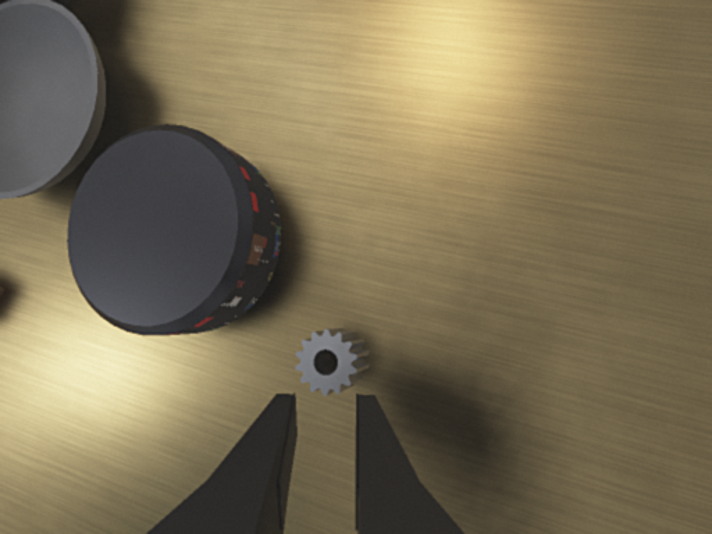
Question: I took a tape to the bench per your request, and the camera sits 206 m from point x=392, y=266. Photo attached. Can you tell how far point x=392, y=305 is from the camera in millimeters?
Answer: I'd estimate 204 mm.

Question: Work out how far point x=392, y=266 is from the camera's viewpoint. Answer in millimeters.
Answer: That 206 m doesn't fit this picture. I'd estimate 206 mm.

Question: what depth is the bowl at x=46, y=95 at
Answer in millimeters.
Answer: Maybe 255 mm.

